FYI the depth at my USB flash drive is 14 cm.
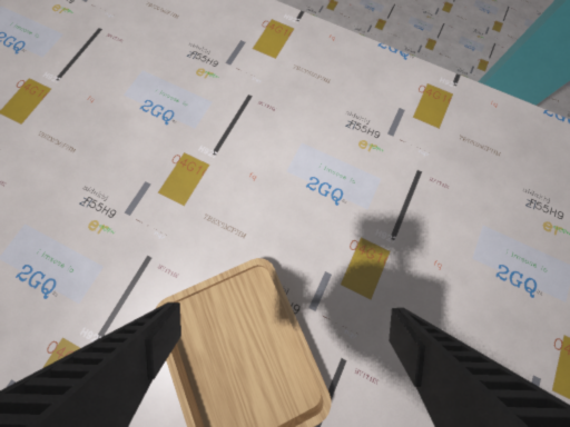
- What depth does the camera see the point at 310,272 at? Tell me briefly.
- The point at 310,272 sits about 27.5 cm away.
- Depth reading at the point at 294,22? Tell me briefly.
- 35.4 cm, roughly.
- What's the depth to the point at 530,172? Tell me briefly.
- Around 30.8 cm.
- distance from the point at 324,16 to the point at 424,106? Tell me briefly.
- Looks like 153.8 cm.
